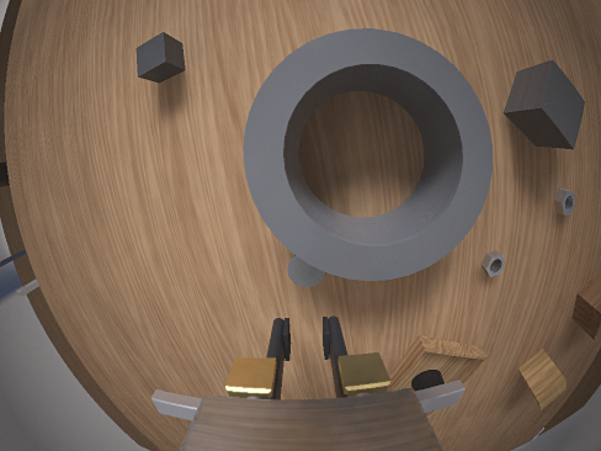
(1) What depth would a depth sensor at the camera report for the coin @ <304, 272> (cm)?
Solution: About 16.1 centimeters
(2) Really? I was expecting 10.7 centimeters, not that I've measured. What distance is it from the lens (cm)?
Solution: About 16.1 centimeters
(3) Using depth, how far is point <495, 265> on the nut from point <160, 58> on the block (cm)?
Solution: About 26.5 centimeters
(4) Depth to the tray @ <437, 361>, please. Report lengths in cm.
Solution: About 17.2 centimeters
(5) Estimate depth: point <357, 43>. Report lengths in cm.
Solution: About 7.9 centimeters
